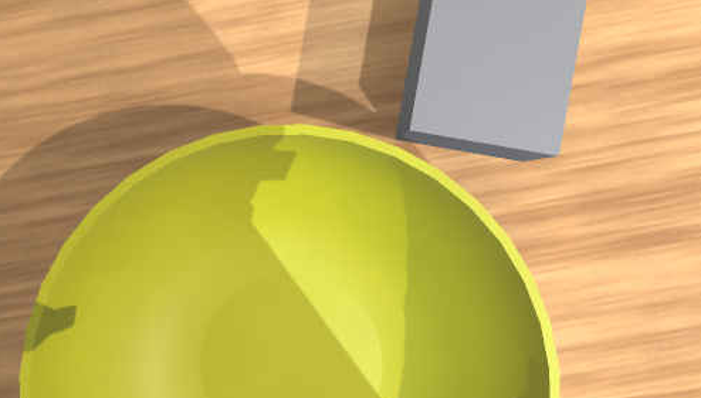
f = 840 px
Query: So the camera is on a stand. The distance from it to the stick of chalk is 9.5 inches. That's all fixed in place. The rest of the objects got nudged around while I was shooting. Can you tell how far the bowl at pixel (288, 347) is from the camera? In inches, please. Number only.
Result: 11.7
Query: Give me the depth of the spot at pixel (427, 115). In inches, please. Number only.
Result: 10.2
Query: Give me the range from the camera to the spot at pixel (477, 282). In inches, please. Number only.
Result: 10.9
